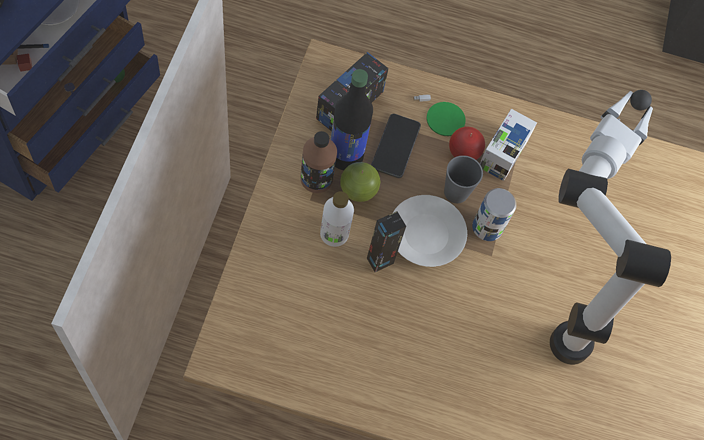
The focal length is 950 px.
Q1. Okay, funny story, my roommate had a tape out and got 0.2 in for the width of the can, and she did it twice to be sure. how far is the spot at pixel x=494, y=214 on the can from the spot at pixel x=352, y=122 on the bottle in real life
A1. 1.1 ft

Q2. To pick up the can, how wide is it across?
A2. It looks closer to 0.2 ft, so I'd double-check that 0.2 in.

